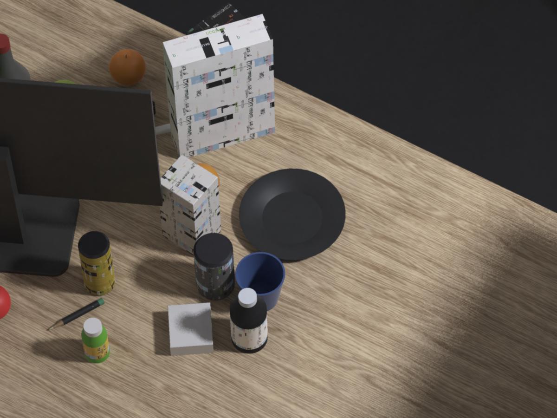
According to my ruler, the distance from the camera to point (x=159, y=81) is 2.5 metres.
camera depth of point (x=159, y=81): 2.5 metres
